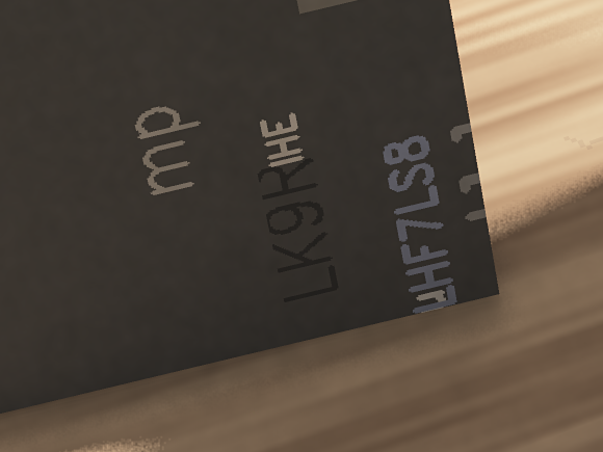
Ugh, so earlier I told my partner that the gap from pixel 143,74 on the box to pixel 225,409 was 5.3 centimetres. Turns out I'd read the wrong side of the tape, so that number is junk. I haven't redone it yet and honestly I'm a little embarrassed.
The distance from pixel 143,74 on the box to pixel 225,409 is 5.8 centimetres.
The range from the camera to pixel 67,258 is 80.1 centimetres.
